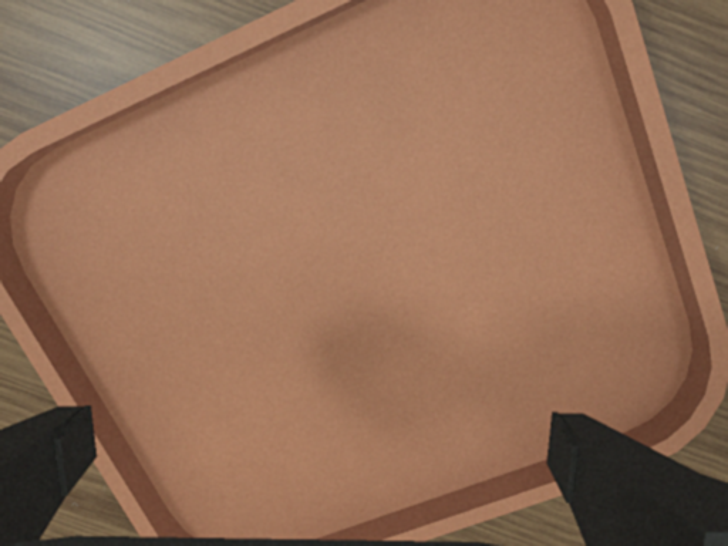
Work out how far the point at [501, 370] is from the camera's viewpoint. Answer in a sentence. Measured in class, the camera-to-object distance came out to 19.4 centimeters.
No need to estimate: it's 19.4 centimeters.
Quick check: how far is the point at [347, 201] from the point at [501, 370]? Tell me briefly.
Straight line: 7.2 centimeters.
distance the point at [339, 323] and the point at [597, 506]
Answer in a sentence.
It comes to 10.7 centimeters.
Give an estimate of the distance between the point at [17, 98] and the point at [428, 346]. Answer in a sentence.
I get 14.2 centimeters.
